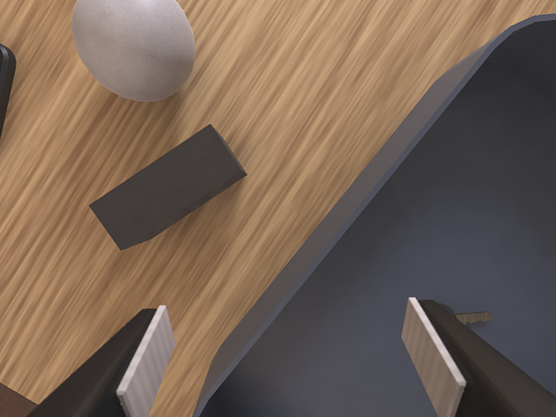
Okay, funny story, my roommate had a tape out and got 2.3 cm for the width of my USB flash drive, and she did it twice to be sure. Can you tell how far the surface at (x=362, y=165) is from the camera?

About 18 cm.

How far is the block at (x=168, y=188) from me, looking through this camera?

I'd estimate 14.2 cm.

